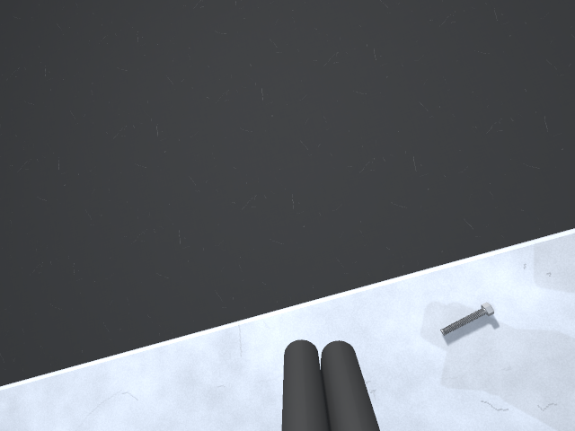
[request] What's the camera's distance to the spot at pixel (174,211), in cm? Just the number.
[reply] 103.5
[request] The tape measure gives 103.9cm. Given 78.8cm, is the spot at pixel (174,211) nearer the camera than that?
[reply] nope
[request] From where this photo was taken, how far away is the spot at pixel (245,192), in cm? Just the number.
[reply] 101.4
